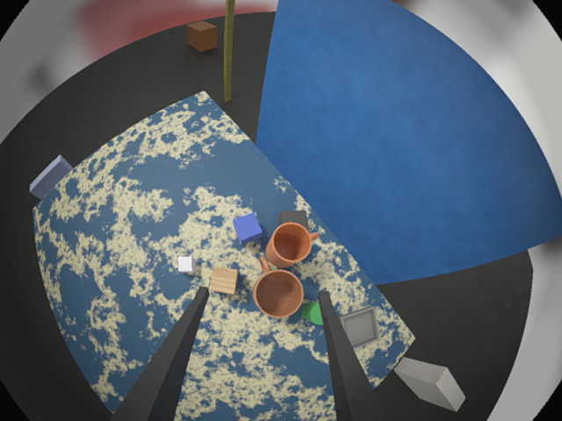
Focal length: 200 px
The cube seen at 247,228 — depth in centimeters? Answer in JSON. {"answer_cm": 42.6}
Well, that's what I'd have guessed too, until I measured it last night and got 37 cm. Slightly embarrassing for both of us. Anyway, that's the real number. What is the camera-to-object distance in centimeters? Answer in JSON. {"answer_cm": 37}
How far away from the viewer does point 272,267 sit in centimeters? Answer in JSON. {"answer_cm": 39.3}
